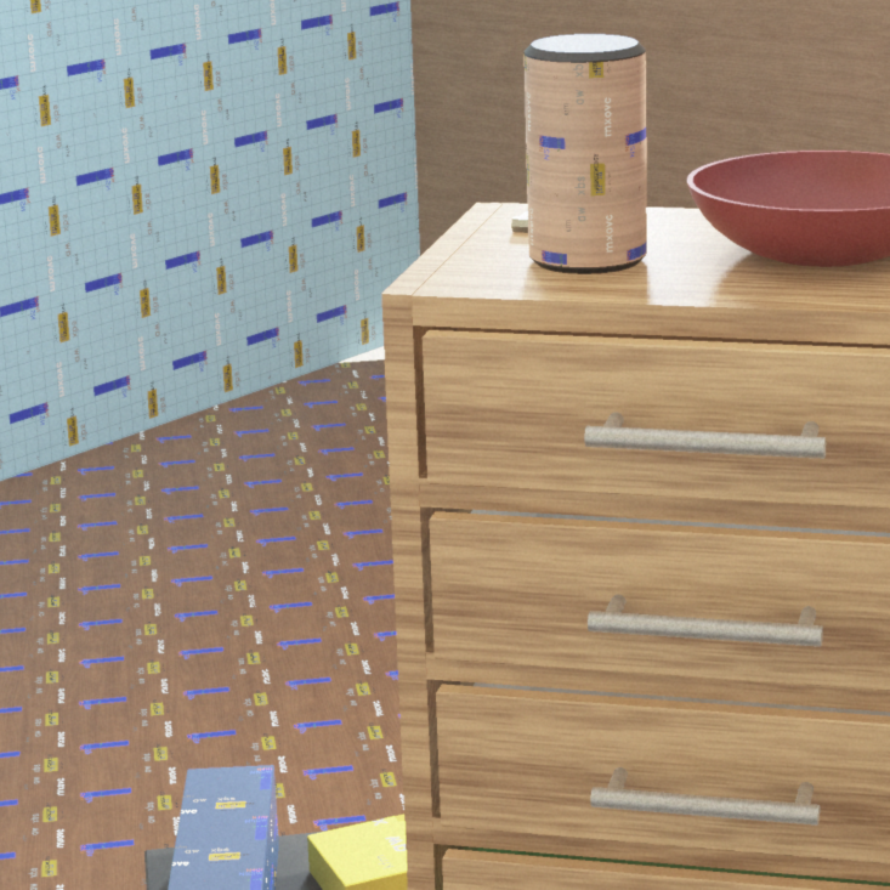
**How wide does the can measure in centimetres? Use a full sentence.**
For the can, the width is 6 centimetres.

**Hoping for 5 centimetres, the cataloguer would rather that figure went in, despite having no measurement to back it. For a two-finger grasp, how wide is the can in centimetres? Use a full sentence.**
The true width of the can is 6 centimetres.

